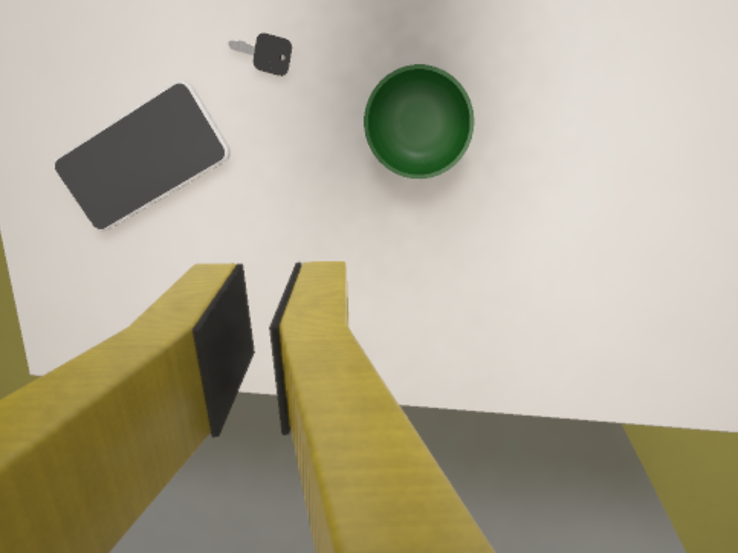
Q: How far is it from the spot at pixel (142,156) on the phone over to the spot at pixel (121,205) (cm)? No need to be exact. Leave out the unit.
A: 5
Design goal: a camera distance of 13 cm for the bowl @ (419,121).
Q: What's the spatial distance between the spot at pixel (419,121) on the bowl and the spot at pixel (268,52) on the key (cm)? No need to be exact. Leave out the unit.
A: 12
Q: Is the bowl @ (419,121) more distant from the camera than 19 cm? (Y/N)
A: Y
